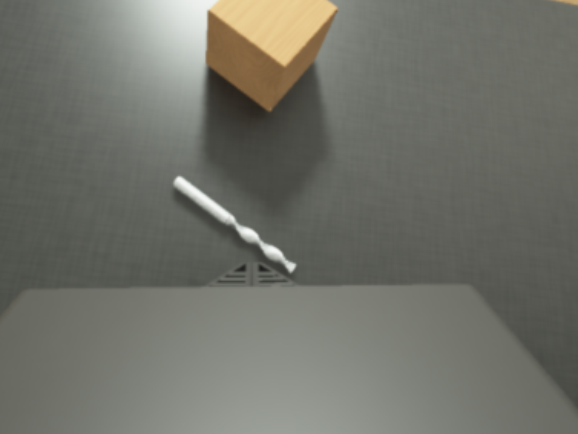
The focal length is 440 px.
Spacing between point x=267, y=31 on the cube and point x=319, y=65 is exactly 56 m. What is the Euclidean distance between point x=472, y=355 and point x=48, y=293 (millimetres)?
Approximately 77 mm.

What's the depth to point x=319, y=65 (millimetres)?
Approximately 232 mm.

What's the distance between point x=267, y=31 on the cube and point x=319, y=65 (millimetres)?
Roughly 56 mm. The 56 m figure must have the wrong number or unit.

